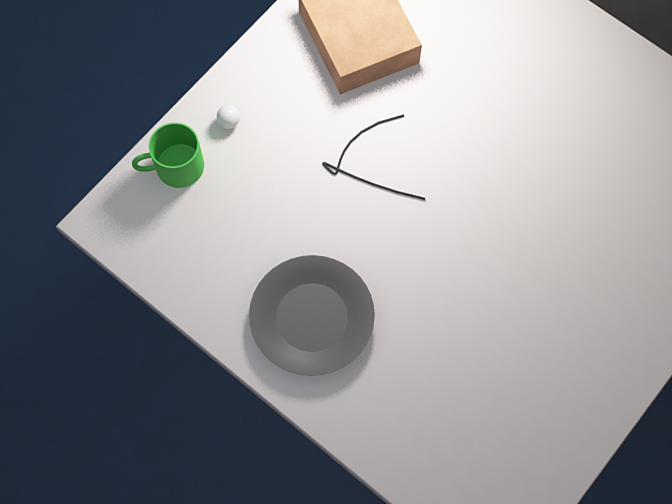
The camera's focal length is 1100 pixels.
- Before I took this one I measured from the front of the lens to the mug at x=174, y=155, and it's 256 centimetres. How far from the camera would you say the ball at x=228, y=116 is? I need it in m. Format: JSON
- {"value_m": 2.54}
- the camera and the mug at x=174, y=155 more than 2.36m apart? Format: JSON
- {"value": true}
